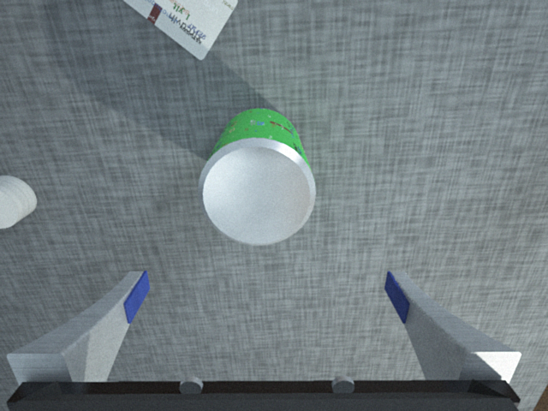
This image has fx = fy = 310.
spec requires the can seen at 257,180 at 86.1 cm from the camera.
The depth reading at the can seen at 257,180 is 18.6 cm.
